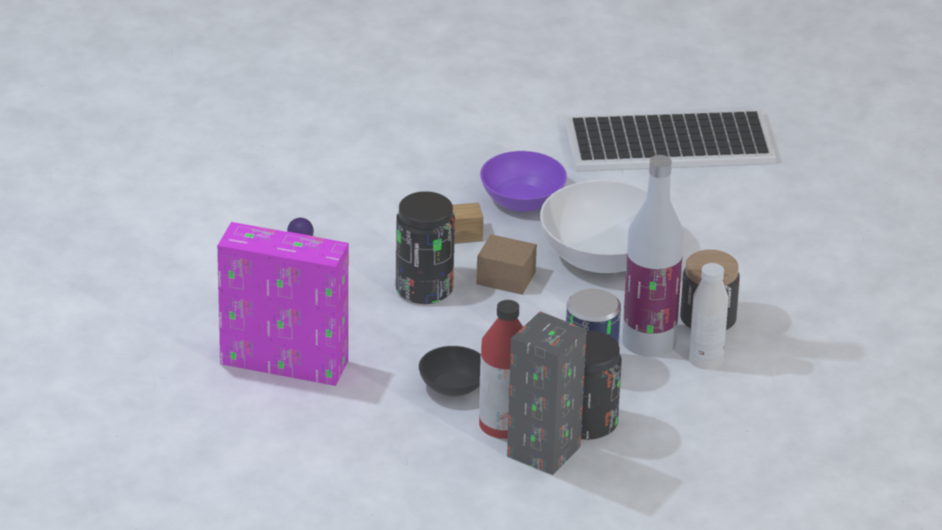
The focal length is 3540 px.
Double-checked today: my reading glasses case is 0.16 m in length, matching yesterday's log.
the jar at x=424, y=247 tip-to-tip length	0.16 m
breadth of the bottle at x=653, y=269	0.07 m
